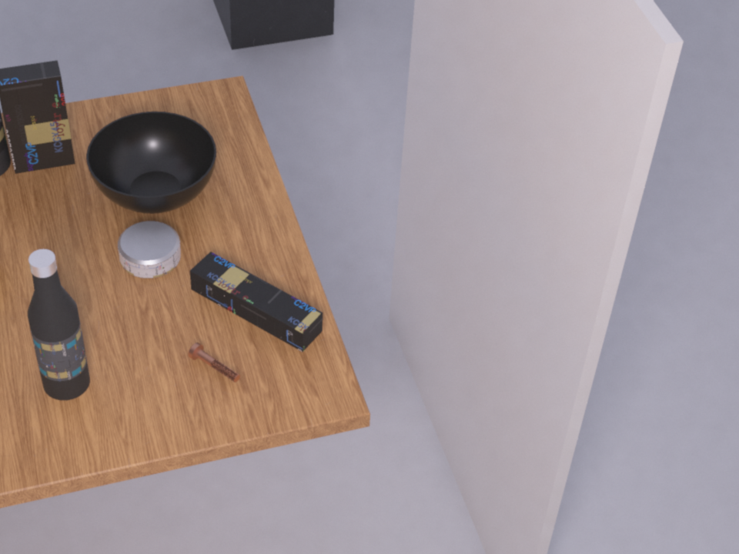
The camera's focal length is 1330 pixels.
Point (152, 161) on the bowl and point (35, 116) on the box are 0.18 m apart.
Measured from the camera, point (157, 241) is 1.84 m away.
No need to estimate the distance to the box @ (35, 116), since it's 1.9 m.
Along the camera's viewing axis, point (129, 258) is 1.81 m out.
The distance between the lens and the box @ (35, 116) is 1.9 m.
